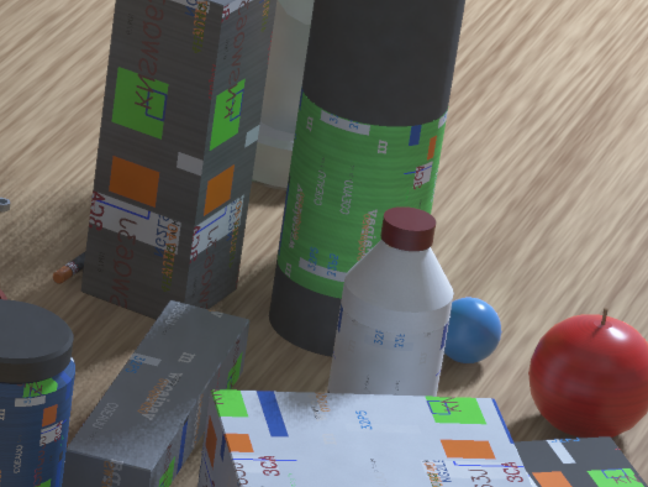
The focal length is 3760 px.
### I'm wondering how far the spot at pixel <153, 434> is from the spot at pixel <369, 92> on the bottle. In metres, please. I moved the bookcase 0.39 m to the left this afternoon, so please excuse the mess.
0.25 m

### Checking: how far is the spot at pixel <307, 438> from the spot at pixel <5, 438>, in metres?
0.18 m

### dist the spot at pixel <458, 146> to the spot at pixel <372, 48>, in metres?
0.39 m

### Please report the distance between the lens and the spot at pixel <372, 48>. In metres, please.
2.17 m

